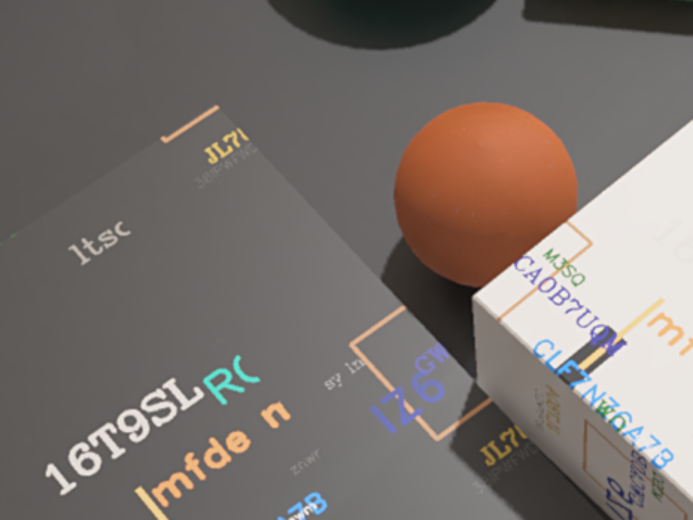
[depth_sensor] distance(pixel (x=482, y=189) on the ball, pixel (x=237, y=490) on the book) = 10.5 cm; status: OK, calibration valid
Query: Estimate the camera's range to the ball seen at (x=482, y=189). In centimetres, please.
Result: The camera is 60.5 cm from the ball seen at (x=482, y=189).
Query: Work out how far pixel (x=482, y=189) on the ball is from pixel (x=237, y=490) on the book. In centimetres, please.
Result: Using the given value, 10.5 cm.
